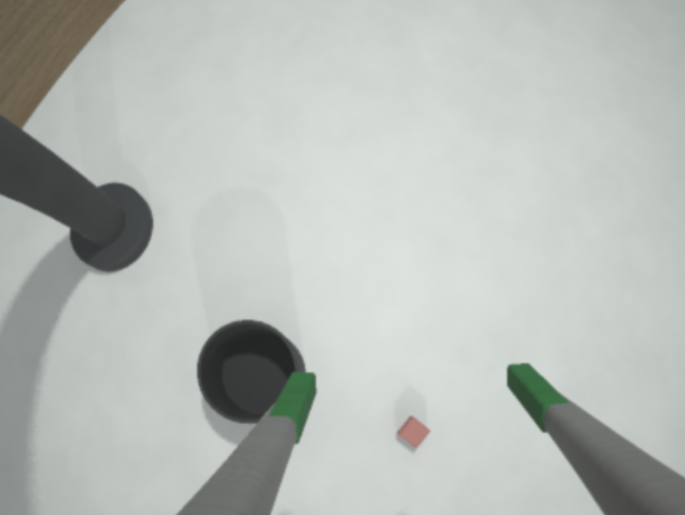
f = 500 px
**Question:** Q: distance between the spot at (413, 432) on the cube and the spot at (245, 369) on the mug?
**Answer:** 15.9 centimetres

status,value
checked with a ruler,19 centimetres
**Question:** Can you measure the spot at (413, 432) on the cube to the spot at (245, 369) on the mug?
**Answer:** 19 centimetres

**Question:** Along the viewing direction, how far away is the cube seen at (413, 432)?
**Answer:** 48.7 centimetres

